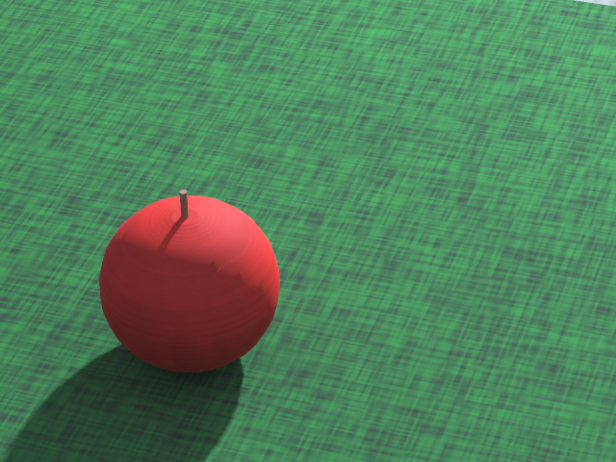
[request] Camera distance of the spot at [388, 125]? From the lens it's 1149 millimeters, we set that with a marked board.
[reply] 1149 millimeters
